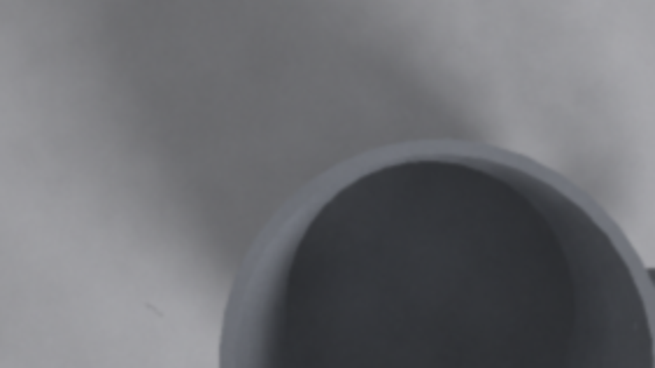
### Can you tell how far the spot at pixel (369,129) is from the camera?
roughly 265 millimeters

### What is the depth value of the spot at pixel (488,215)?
roughly 258 millimeters

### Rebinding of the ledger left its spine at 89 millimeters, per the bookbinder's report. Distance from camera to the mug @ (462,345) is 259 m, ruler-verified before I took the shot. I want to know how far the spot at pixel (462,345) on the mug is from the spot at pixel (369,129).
roughly 69 millimeters

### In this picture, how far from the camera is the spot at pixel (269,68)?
roughly 267 millimeters

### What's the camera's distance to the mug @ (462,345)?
259 m can't be right. It looks like about 259 millimeters.

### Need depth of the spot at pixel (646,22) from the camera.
roughly 258 millimeters

